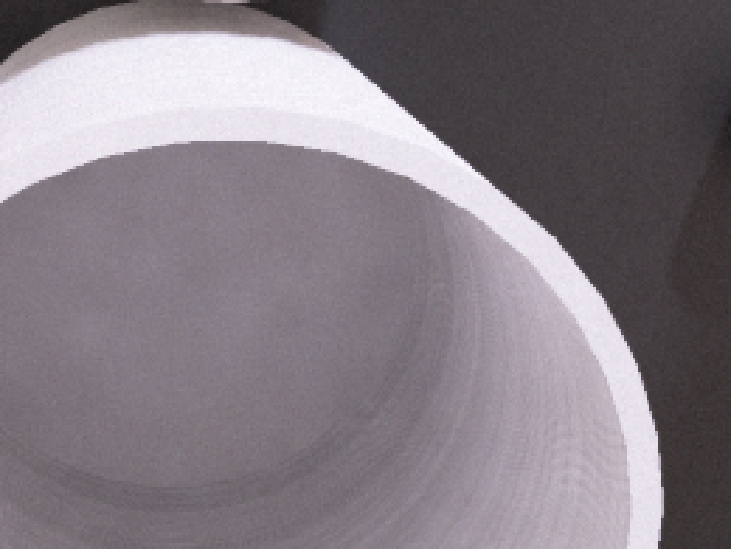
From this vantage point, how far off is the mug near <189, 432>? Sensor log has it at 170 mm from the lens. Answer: 170 mm
